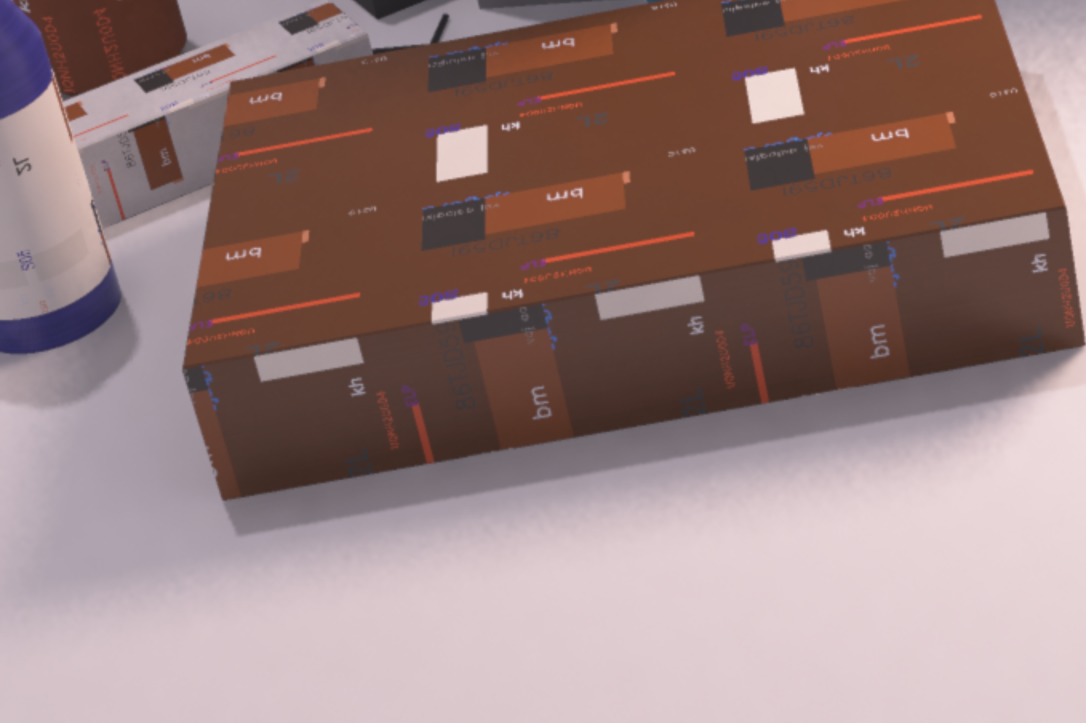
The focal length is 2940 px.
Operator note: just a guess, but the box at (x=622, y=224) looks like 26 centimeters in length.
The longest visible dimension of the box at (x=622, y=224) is 27.9 centimeters.
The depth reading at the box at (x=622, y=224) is 94.8 centimeters.
